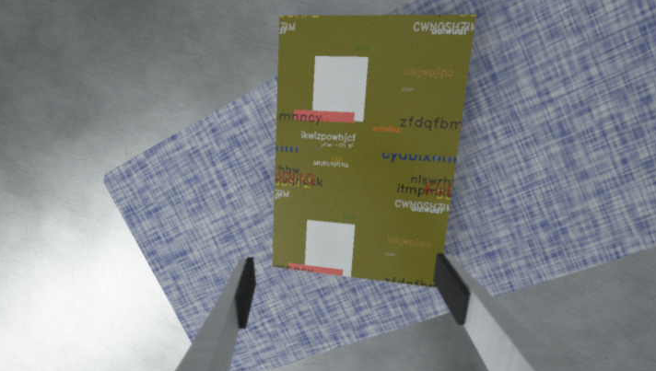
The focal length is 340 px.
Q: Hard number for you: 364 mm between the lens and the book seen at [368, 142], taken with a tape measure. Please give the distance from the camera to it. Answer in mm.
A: 364
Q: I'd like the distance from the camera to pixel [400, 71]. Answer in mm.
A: 348
